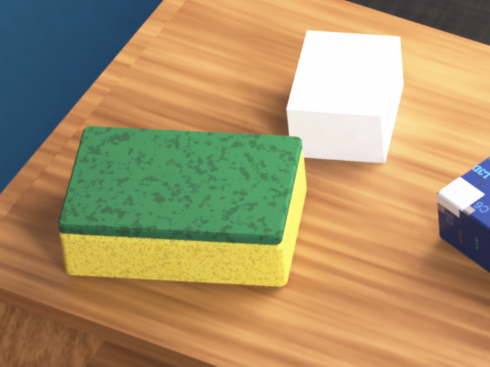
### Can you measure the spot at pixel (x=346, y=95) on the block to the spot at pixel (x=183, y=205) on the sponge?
0.1 m

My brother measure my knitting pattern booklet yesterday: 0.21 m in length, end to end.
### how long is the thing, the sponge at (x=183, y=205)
0.1 m

